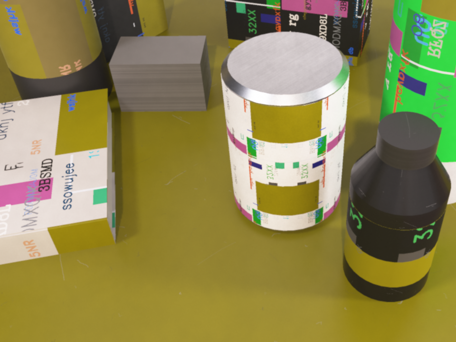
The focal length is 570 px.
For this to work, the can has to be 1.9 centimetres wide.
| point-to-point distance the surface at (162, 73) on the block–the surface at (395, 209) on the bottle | 24.4 centimetres |
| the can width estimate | 7 centimetres |
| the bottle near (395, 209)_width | 5 centimetres |
